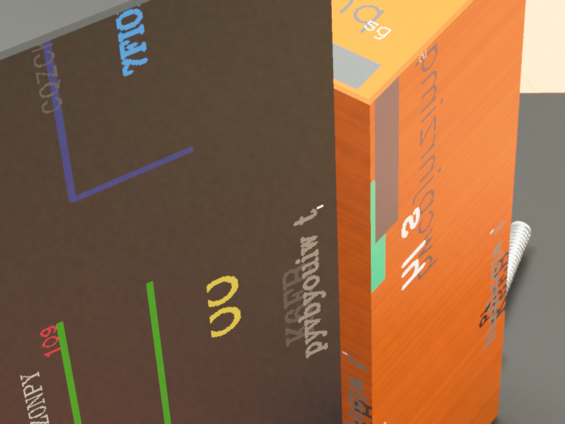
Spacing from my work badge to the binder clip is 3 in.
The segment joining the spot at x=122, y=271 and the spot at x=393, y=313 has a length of 8 in.
